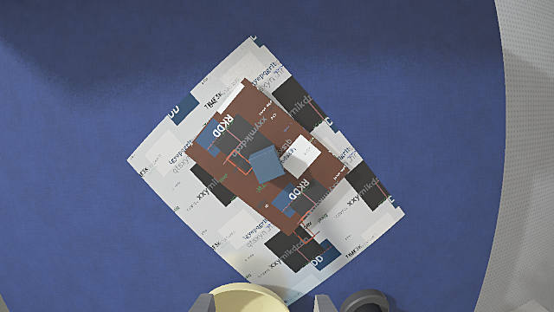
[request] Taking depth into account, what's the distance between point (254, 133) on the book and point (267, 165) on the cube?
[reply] 52 mm.
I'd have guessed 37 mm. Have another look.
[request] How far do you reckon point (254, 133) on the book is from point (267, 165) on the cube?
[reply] 52 mm.
